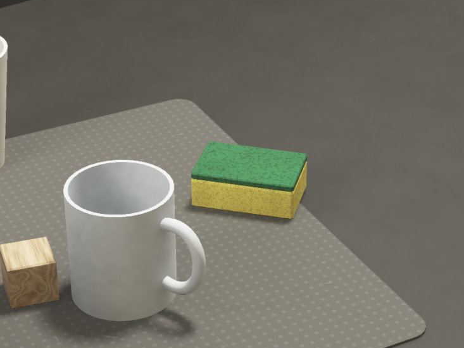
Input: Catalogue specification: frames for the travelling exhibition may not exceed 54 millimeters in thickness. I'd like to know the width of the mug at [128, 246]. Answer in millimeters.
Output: 101 millimeters.
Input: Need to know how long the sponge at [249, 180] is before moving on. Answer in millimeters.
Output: 102 millimeters.
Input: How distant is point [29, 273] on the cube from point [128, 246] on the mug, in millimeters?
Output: 89 millimeters.
